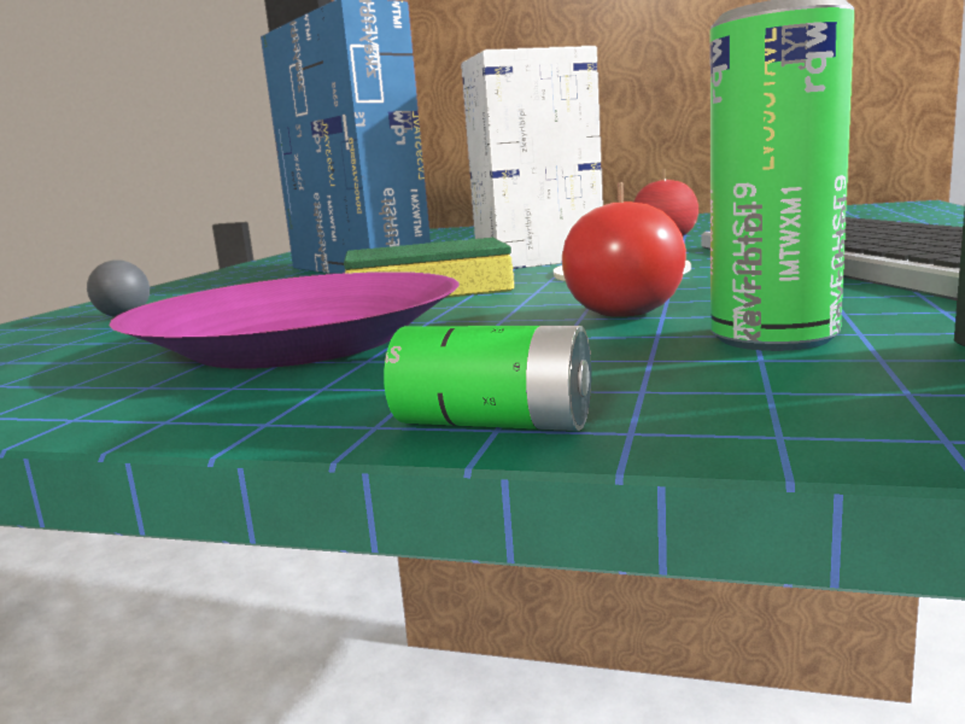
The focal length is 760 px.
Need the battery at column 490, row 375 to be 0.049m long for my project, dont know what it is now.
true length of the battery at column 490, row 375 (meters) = 0.065
